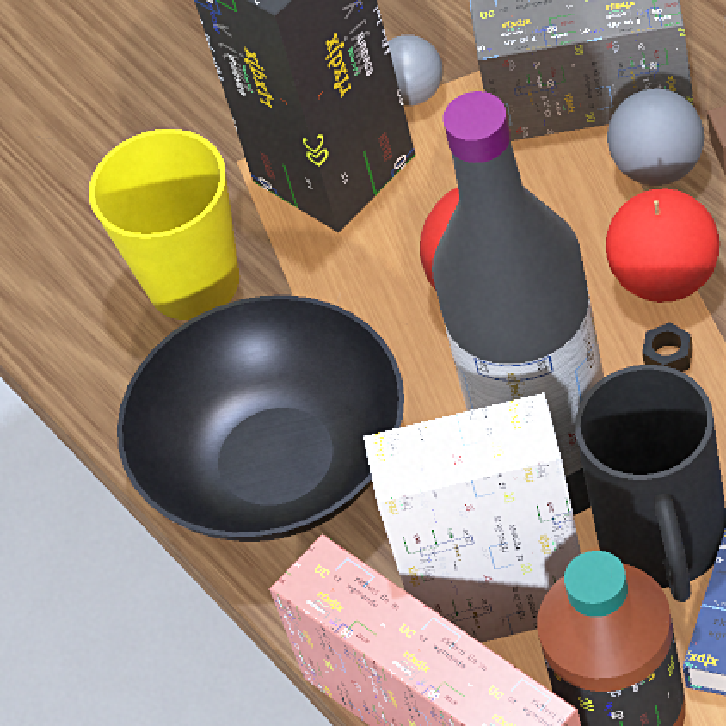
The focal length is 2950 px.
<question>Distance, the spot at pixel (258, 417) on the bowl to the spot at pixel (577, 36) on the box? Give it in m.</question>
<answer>0.29</answer>
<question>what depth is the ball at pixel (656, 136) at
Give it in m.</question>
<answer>1.7</answer>
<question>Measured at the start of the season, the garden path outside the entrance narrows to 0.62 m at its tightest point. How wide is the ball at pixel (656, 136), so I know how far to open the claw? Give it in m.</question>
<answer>0.05</answer>
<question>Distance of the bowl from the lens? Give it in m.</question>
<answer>1.67</answer>
